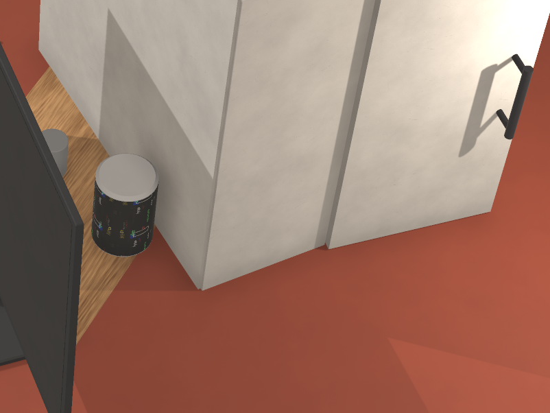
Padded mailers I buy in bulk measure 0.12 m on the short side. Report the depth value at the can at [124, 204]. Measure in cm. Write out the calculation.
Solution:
True size ≈ 7.3 cm
Edge pixels: (93, 201), (155, 208)
Size in the image = sqrt((155 - 93)^2 + (208 - 201)^2) = 62 px
Focal length ≈ 2030 px
Depth = focal length * true size / size in the image = 2030 * 7.3 / 62 = 239.0 cm
